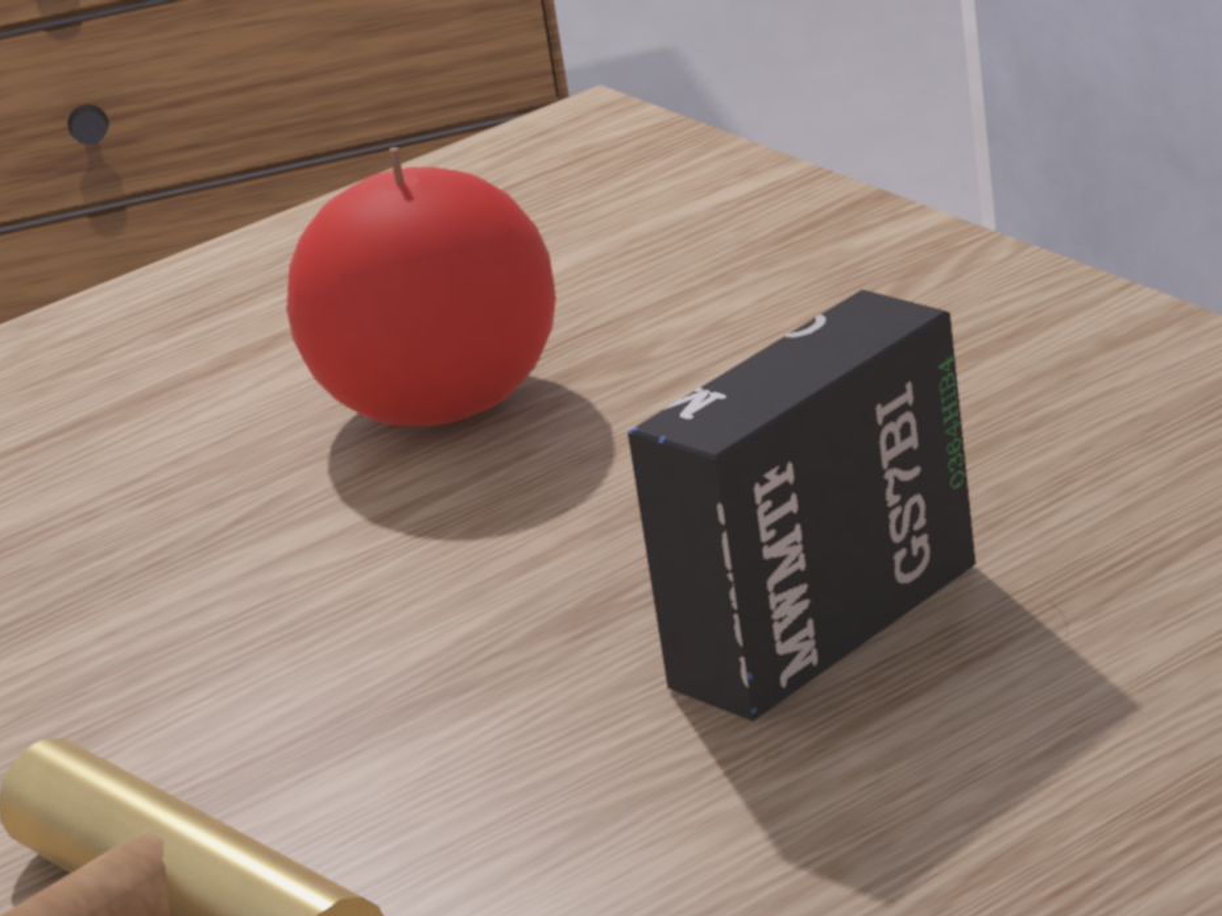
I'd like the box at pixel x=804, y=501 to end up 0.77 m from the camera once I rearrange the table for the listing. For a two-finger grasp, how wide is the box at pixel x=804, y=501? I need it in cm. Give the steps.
Distance from the camera ≈ 78.3 cm
Endpoints: (653, 598), (960, 412)
Size in the image = √((960 − 653)² + (598 − 412)²) = 359 px
Focal length ≈ 3250 px
Actual size = distance from the camera × size in the image ÷ focal length = 78.3 × 359 ÷ 3250 = 8.6 cm
